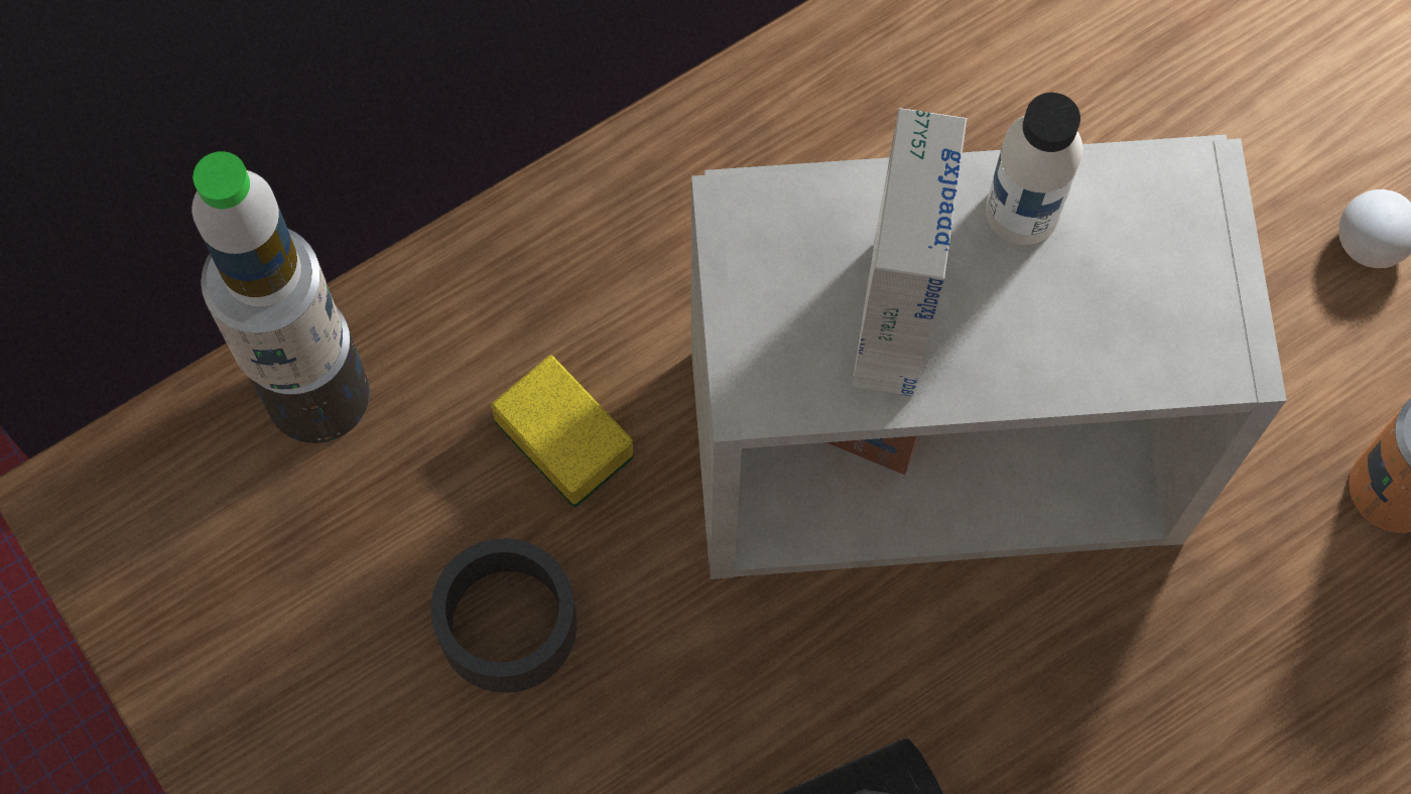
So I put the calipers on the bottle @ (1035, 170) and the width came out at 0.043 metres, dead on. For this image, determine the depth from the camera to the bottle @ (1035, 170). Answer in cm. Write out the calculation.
Physical size = 4.3 cm (given)
Edges: (998, 155), (1072, 180)
Size in the image = sqrt((1072 - 998)^2 + (180 - 155)^2) = 78 px
Focal length ≈ 2300 px
Distance from the camera = focal length * physical size / size in the image = 2300 * 4.3 / 78 = 126.8 cm
